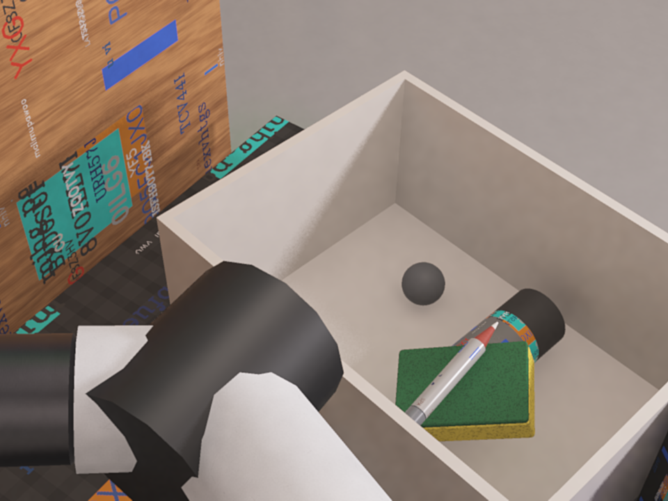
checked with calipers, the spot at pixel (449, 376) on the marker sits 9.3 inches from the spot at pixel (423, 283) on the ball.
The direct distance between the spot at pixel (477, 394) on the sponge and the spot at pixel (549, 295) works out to 10.6 inches.
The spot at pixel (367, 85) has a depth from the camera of 123.1 inches.
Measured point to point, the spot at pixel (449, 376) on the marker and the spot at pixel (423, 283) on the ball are 9.3 inches apart.
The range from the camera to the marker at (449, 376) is 40.3 inches.
